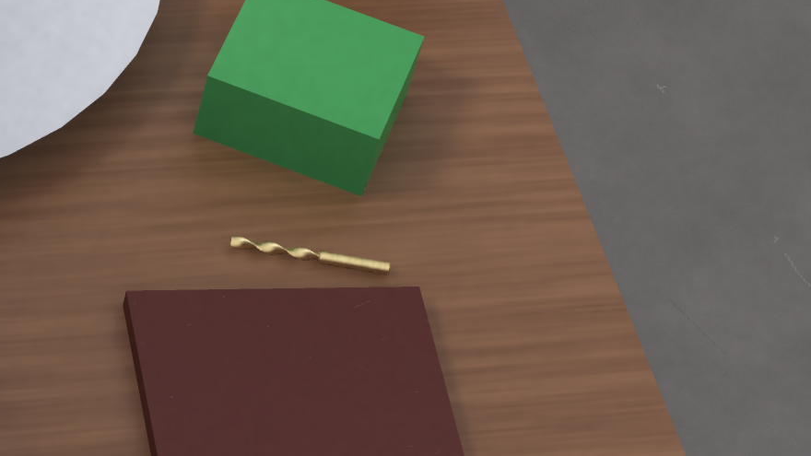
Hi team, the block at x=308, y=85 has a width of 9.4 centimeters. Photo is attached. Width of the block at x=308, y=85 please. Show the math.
Real size = 9.4 cm (from the question)
So the width is 9.4 cm.
